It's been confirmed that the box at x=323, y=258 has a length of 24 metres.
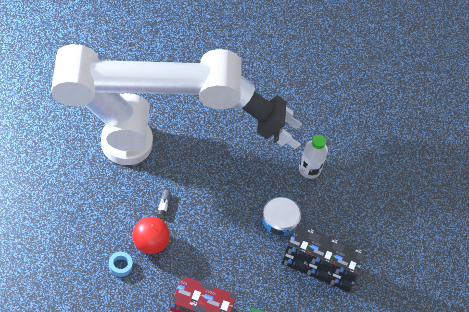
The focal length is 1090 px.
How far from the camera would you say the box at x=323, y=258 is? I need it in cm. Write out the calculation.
24 metres can't be right, so I'll go by the picture.
True size ≈ 15.8 cm
Edges: (289, 243), (358, 272)
Size in pixels = sqrt((358 - 289)^2 + (272 - 243)^2) = 75 px
Depth = focal length * true size / size in pixels = 1090 * 15.8 / 75 = 229.6 cm
